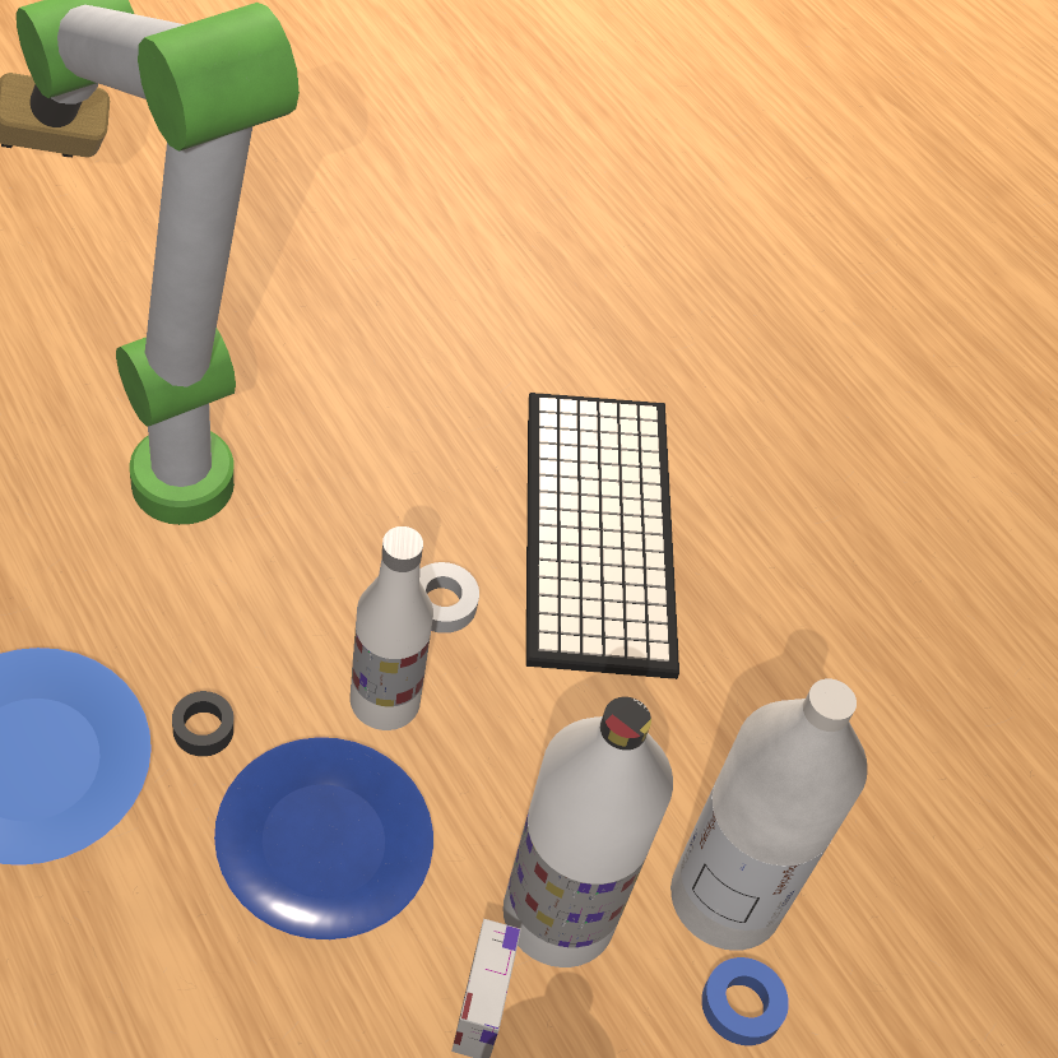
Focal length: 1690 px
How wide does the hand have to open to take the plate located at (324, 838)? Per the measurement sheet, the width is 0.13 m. 0.13 m
